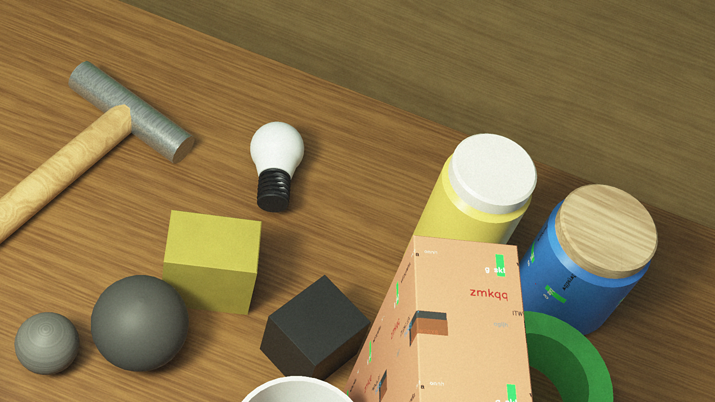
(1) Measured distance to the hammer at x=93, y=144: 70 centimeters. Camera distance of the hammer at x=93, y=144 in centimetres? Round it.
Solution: 70 centimeters
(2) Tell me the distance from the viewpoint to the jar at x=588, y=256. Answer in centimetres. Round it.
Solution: ~64 centimeters
